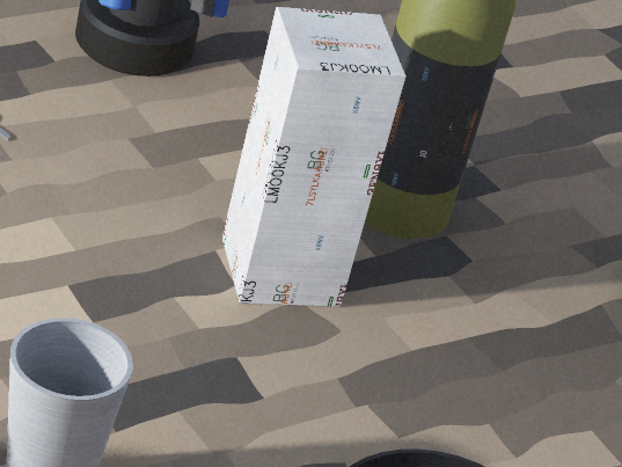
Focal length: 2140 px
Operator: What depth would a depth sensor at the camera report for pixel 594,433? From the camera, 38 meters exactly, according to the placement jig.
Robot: Roughly 1.412 meters. The 38 meters figure must have the wrong number or unit.
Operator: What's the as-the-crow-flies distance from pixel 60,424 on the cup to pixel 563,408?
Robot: approximately 0.389 meters
